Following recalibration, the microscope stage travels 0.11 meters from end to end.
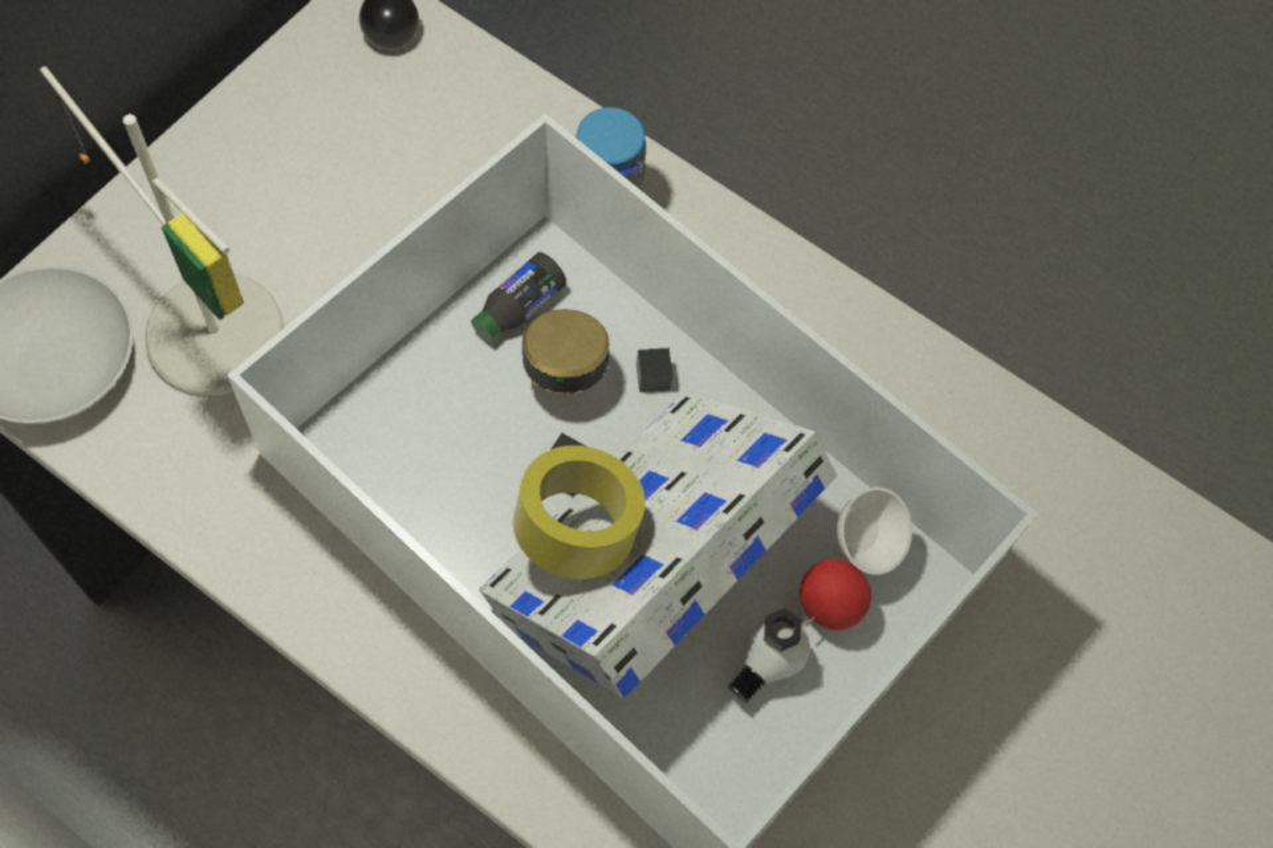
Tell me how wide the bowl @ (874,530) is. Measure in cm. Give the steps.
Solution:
Depth ≈ 143.9 cm
Opposite edges: (840, 548), (908, 514)
Span in pixels = √((908 − 840)² + (548 − 514)²) = 76 px
Focal length ≈ 1520 px
True span = depth × span in pixels / focal length = 143.9 × 76 / 1520 = 7.2 cm
